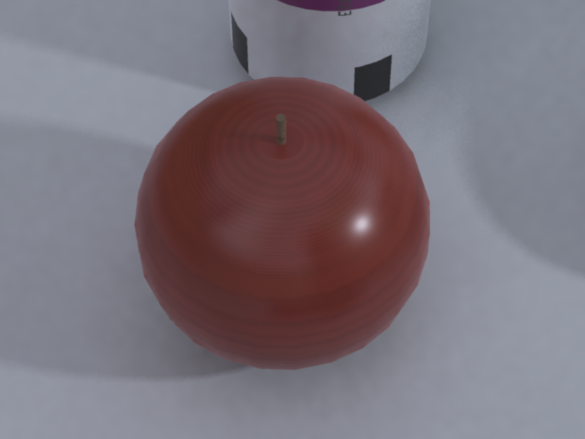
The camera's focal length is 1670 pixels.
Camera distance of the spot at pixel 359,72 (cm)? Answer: Around 53.1cm.
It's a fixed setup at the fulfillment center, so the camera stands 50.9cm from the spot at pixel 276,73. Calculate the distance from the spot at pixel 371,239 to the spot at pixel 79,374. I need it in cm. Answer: Around 10cm.
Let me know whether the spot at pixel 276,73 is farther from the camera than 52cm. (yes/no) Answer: No.
